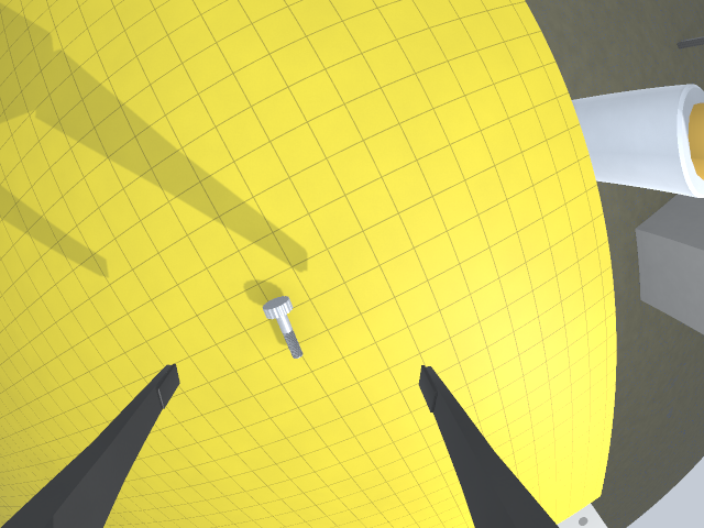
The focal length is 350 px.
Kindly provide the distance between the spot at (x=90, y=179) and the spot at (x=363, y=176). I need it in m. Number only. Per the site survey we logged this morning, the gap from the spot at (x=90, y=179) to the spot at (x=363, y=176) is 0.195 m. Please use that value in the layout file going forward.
0.195

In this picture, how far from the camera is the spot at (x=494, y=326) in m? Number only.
0.261

